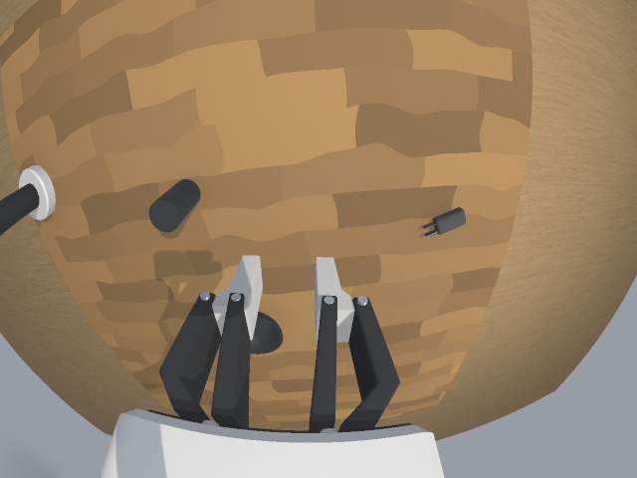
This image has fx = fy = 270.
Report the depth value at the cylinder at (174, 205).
around 23.9 cm
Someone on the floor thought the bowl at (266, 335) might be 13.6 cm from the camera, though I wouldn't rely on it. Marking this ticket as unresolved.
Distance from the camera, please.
around 42 cm
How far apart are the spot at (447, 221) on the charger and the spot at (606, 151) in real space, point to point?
around 203.3 cm
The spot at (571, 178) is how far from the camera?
around 112.5 cm
